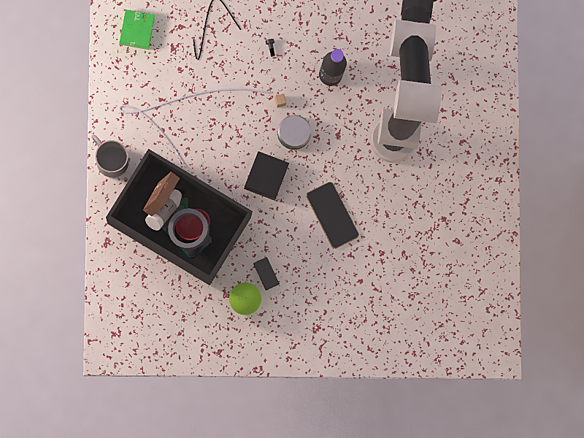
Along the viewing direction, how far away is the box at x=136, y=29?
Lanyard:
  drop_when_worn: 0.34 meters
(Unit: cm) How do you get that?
Physical size ≈ 7.6 cm
Edges: (122, 26), (151, 32)
Apparent size = √((151 − 122)² + (32 − 26)²) = 30 px
Focal length ≈ 2110 px
Depth = focal length × physical size ÷ apparent size = 2110 × 7.6 ÷ 30 = 534.5 cm
